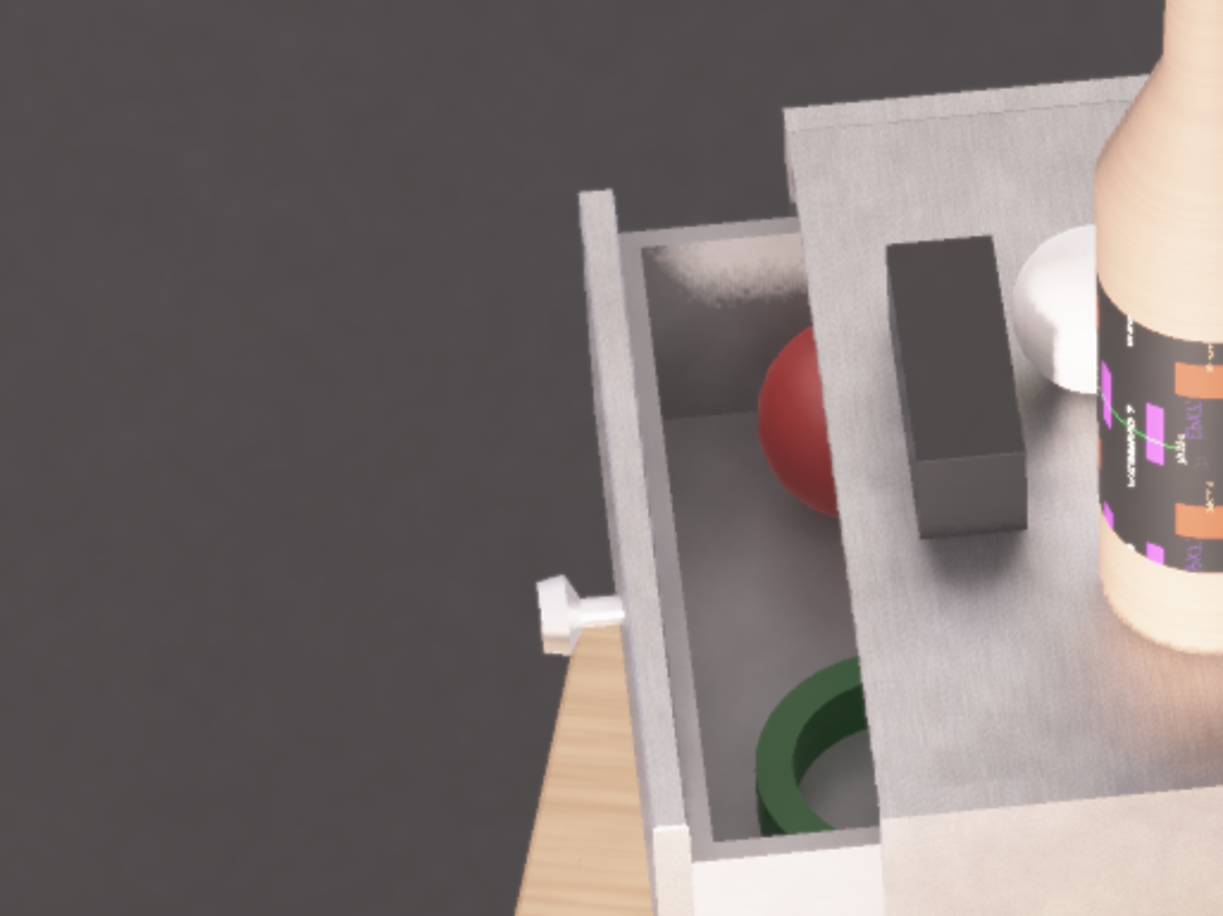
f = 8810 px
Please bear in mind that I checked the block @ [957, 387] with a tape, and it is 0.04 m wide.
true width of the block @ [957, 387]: 0.04 m
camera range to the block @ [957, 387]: 3.01 m
